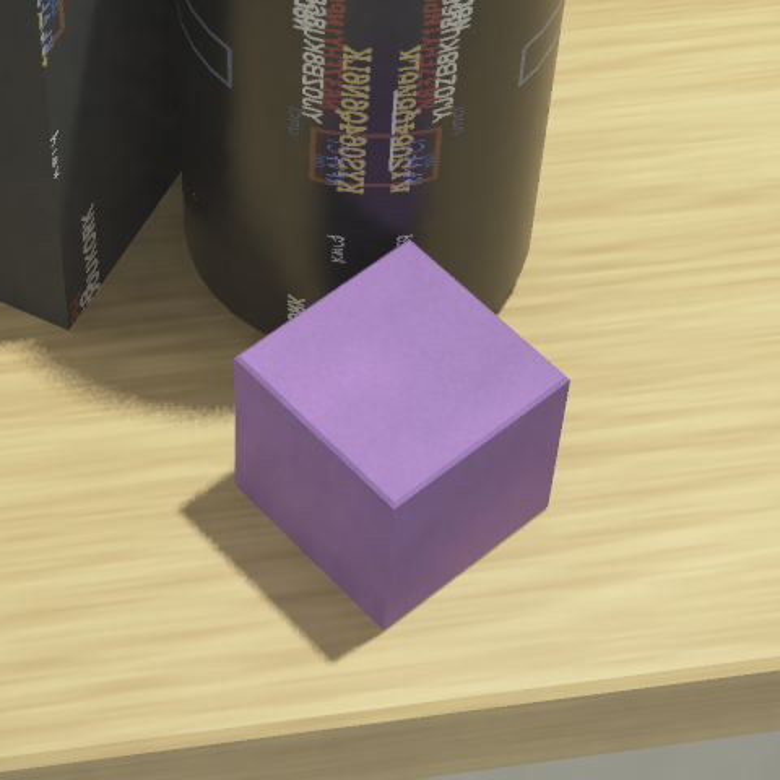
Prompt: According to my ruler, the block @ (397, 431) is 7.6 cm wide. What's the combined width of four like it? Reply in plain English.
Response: Going by the figure you gave, it's 30.4 cm.

